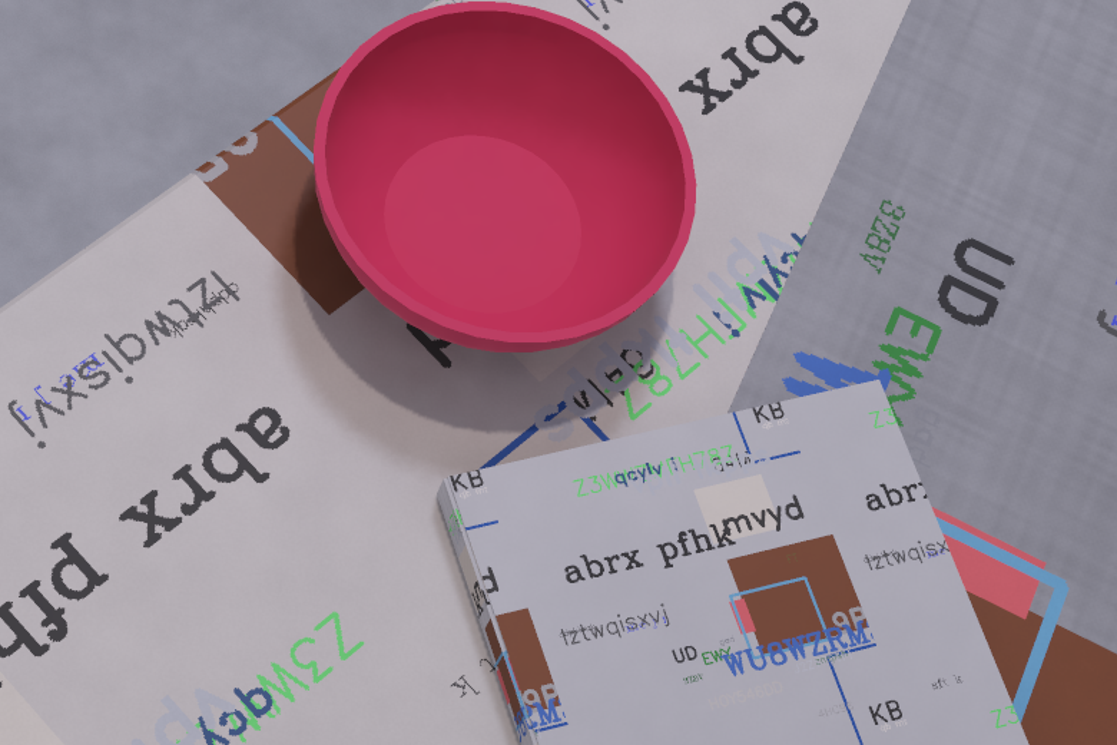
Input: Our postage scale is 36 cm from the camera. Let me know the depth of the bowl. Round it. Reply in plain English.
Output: 84 cm.
